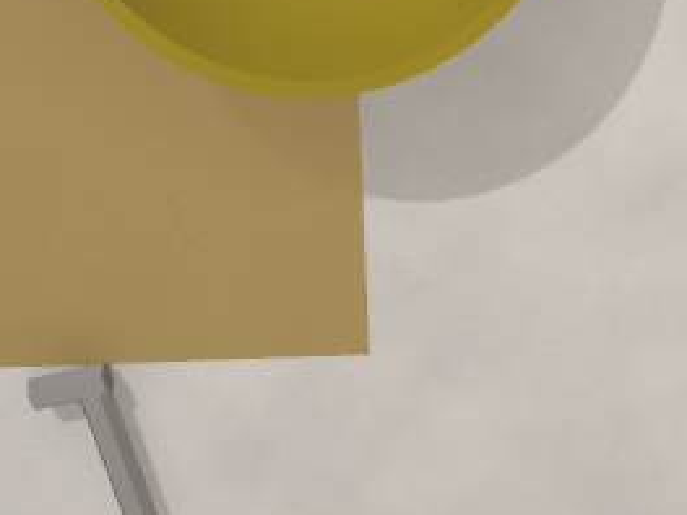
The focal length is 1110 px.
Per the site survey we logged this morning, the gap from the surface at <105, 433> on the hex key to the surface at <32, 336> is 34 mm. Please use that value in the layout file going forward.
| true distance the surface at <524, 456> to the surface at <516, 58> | 119 mm |
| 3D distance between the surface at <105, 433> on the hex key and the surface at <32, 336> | 34 mm |
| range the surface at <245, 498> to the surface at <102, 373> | 60 mm |
